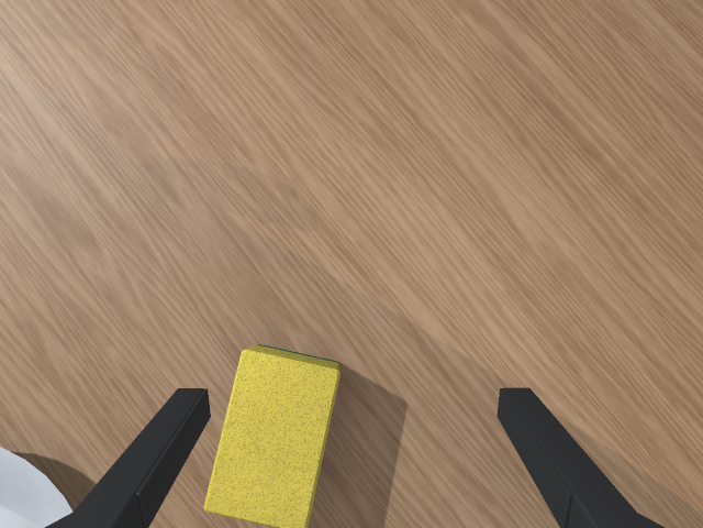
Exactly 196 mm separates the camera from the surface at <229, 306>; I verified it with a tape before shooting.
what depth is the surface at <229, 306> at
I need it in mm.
196
